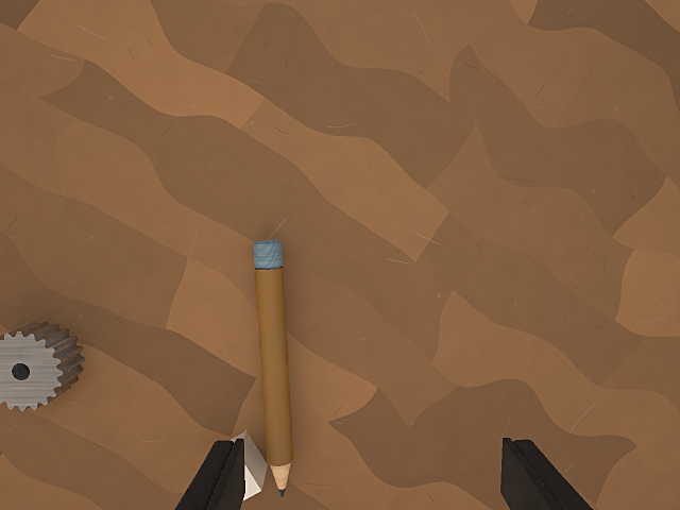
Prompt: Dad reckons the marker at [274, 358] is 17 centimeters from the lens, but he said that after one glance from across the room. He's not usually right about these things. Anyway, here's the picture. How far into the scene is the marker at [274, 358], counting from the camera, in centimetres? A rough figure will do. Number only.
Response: 22

